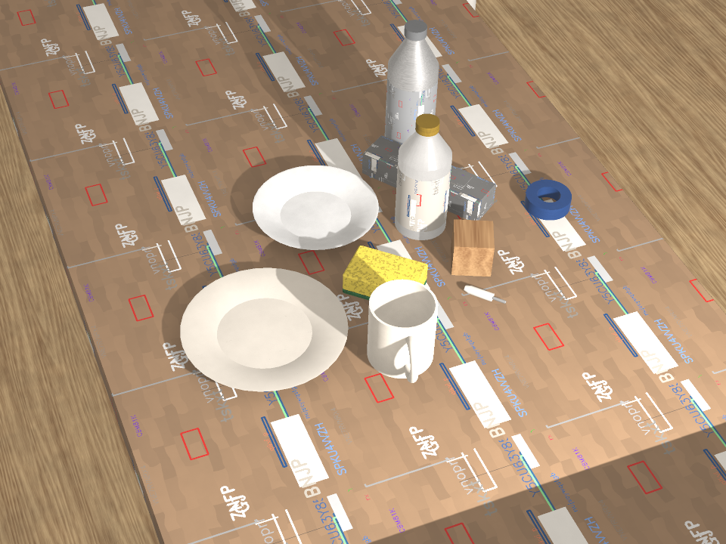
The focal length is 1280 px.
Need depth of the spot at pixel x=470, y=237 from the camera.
1.62 m
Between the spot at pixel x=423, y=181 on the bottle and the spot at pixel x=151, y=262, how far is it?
0.36 m
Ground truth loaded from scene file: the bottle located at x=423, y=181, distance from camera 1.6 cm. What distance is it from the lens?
It looks closer to 1.62 m, so I'd double-check that 1.6 cm.
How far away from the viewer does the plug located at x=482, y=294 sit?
1.61 m
